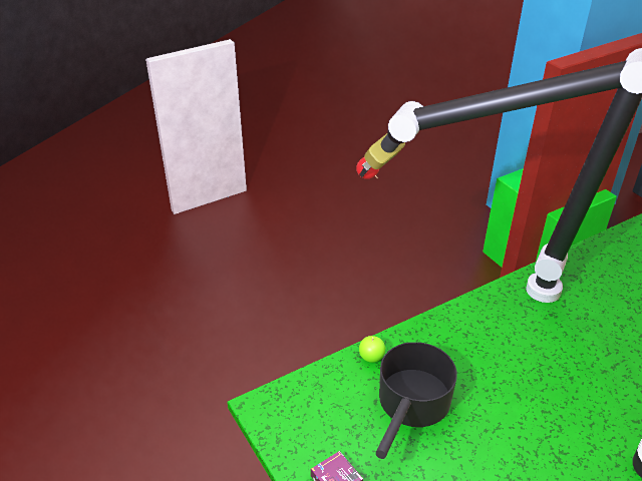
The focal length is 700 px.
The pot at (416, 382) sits 1.64 m from the camera.
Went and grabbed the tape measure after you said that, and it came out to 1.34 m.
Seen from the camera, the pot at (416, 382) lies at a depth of 1.34 m.
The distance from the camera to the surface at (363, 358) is 1.37 m.
